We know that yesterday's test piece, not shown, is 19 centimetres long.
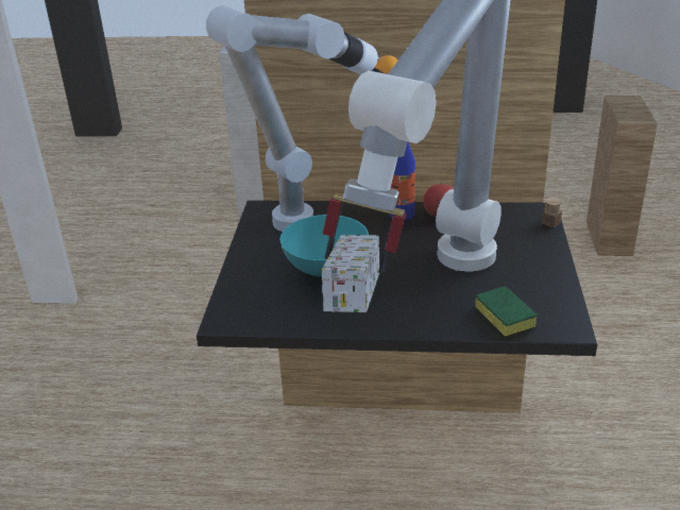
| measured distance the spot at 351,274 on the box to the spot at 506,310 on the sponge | 41 centimetres |
